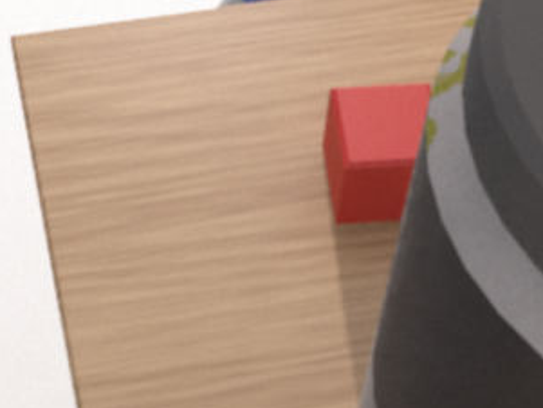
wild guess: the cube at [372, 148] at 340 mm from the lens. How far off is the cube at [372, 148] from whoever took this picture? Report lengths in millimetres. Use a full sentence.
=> The cube at [372, 148] sits 299 mm from the camera.
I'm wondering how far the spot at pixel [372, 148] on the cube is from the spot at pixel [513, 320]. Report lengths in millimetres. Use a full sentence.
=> Taking depth into account, the spot at pixel [372, 148] on the cube and the spot at pixel [513, 320] are 144 mm apart.
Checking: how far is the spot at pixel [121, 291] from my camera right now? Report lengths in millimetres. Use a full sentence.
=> The spot at pixel [121, 291] has a depth from the camera of 301 mm.
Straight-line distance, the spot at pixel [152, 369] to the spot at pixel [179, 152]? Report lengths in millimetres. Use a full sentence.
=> The vector from the spot at pixel [152, 369] to the spot at pixel [179, 152] has a length of 56 mm.
